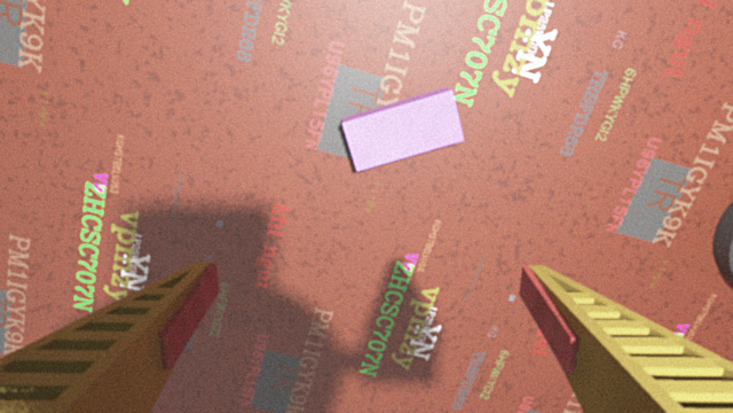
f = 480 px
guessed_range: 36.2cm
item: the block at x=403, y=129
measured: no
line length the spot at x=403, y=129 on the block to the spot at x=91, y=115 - 19.9cm
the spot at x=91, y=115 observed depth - 31cm
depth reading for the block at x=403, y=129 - 29.5cm
